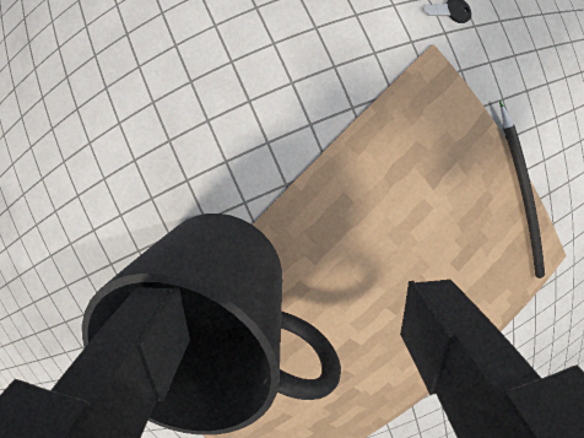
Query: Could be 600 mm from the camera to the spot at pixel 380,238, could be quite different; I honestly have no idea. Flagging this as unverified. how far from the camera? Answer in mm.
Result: 186 mm
